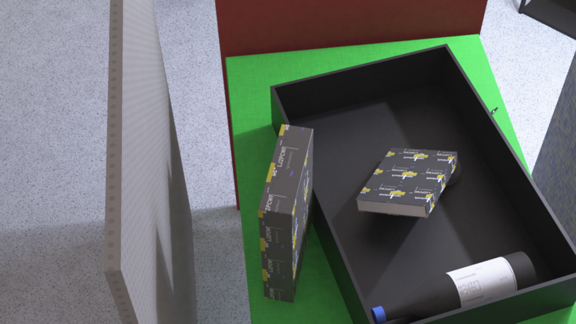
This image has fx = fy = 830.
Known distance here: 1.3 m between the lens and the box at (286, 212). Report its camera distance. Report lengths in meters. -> 1.3 m
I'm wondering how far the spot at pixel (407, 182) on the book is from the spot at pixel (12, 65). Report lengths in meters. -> 1.72 m
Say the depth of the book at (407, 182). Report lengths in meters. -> 1.58 m
